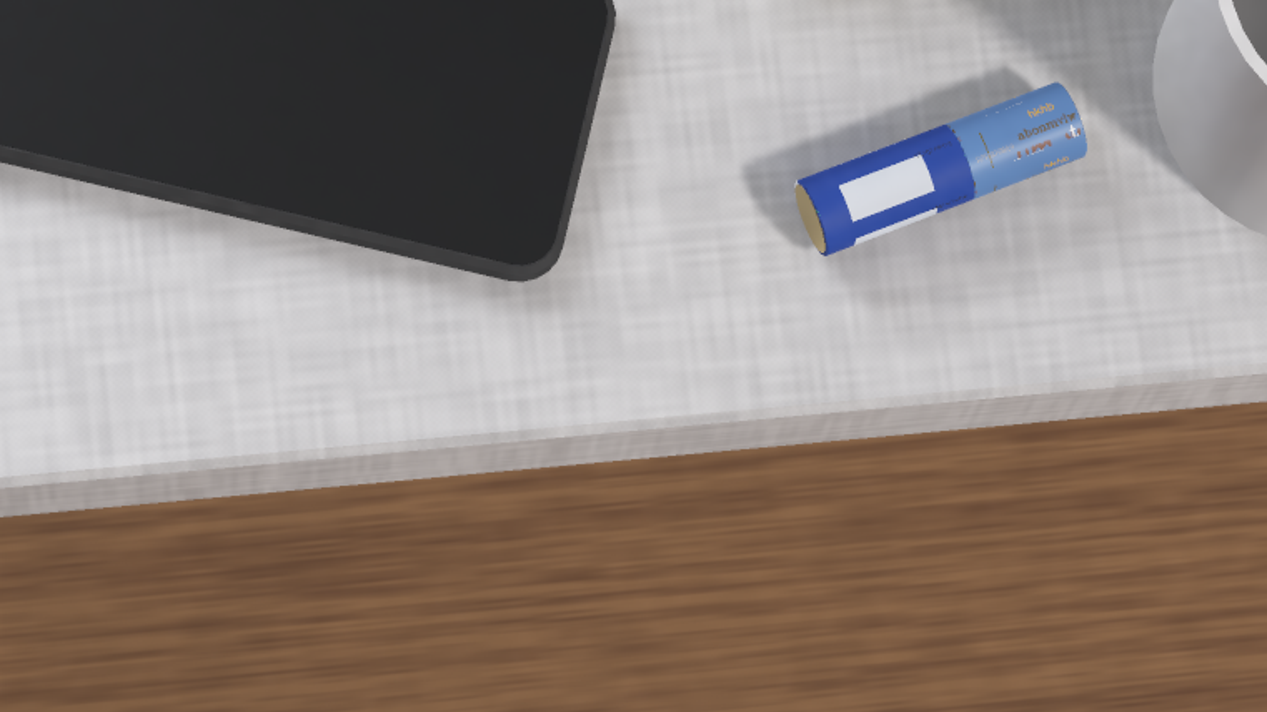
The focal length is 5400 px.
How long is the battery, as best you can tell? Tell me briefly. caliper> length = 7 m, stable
7 m can't be right. It looks like about 7 cm.
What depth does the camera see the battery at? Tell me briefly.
The depth is 121 cm.
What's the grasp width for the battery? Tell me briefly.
Roughly 2 cm.
